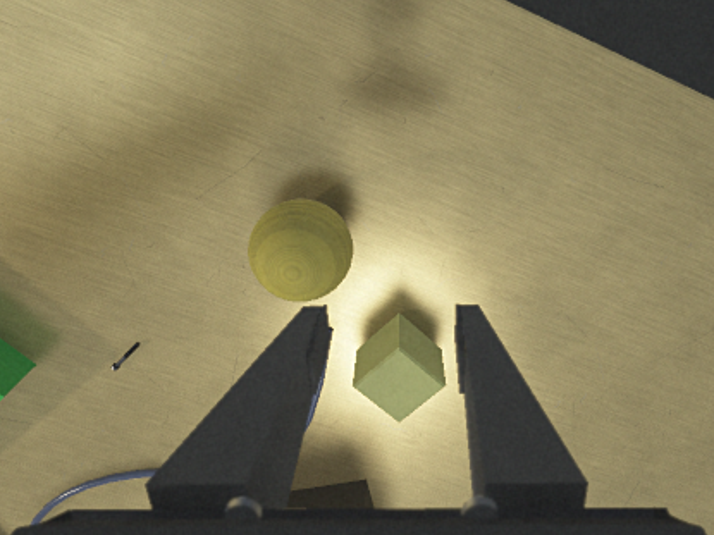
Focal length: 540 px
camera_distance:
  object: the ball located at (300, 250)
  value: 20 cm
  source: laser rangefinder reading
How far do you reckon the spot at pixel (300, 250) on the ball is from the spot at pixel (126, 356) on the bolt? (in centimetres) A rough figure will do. About 12 cm.
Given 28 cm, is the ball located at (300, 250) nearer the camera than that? Yes.
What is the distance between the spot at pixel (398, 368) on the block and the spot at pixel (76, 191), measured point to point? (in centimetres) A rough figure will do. About 15 cm.
